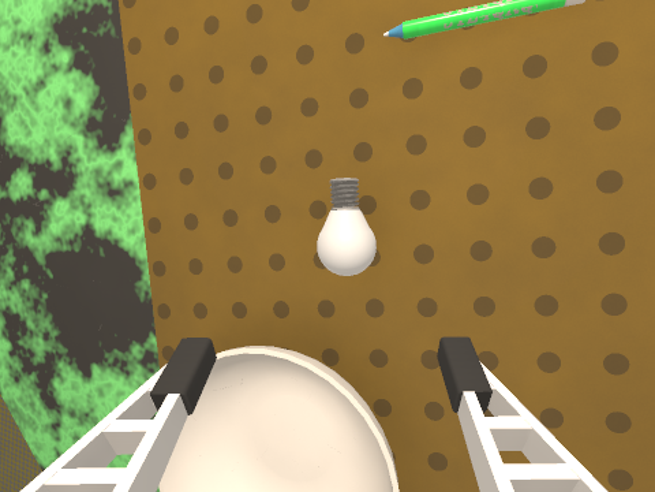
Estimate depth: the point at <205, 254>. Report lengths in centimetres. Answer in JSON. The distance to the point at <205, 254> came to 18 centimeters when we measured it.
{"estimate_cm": 18}
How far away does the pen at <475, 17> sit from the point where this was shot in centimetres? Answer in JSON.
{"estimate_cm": 12.5}
